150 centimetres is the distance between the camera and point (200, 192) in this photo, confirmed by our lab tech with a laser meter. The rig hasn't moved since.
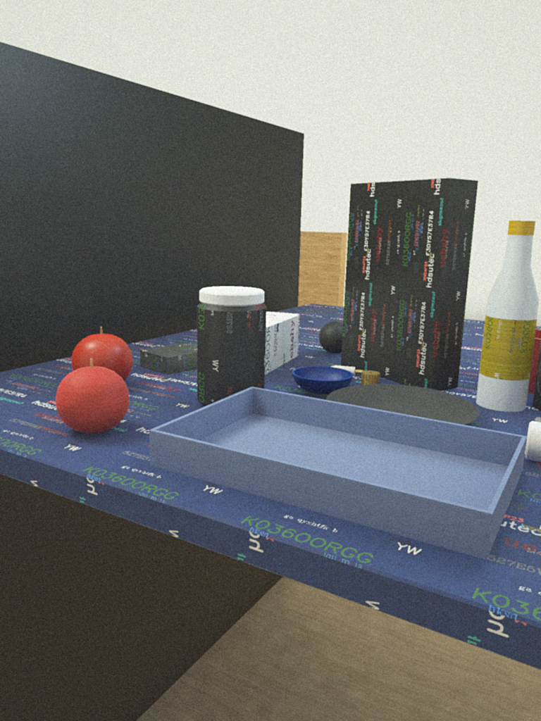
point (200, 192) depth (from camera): 150 centimetres
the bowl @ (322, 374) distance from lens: 98.8 centimetres
